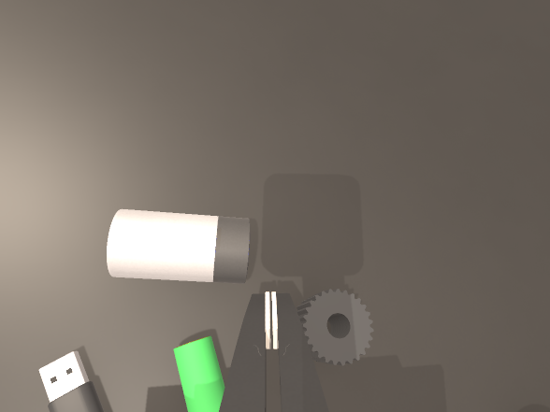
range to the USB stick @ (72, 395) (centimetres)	11.8
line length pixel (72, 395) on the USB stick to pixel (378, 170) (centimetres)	15.9
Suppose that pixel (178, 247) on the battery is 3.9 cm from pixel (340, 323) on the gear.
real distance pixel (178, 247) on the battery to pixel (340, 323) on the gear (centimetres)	3.9
